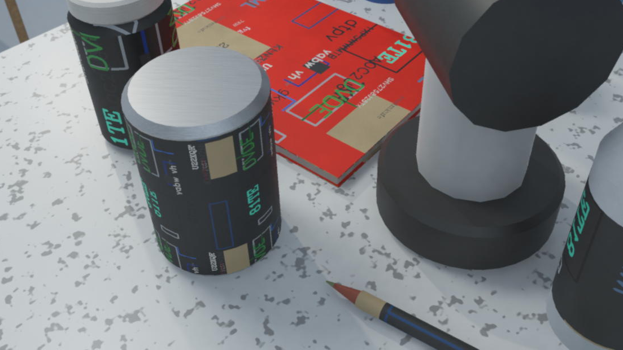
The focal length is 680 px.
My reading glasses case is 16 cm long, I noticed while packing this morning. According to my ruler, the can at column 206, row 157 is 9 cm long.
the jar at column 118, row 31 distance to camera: 29 cm
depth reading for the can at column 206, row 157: 23 cm
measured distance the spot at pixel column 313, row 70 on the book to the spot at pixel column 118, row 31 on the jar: 12 cm
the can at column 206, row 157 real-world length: 9 cm
